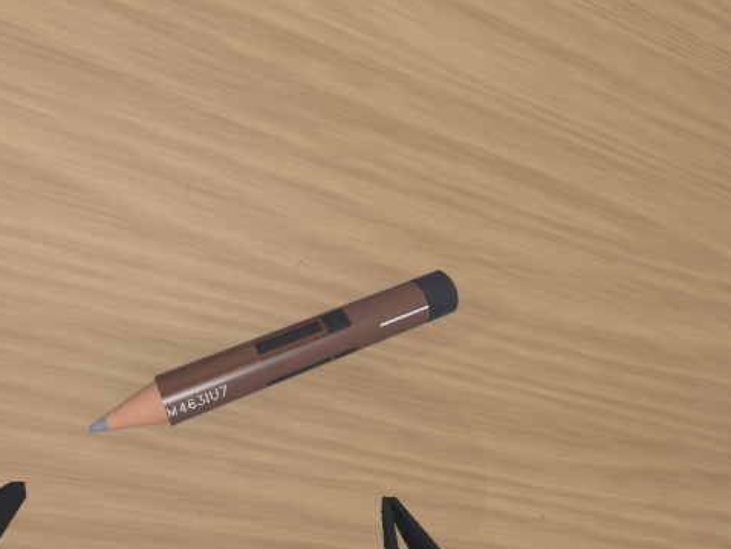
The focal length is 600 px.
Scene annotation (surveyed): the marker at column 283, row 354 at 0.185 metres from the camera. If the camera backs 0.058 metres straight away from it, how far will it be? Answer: 0.243 metres
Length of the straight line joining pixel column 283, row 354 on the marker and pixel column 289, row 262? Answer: 0.034 metres
